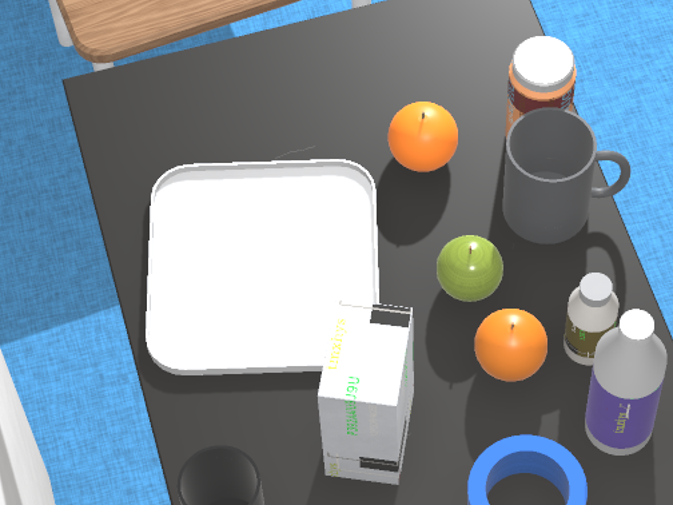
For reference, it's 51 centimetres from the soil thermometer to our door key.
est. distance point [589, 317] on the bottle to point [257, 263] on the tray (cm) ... 35
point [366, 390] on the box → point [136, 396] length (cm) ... 127
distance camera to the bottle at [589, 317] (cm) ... 187
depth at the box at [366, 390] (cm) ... 175
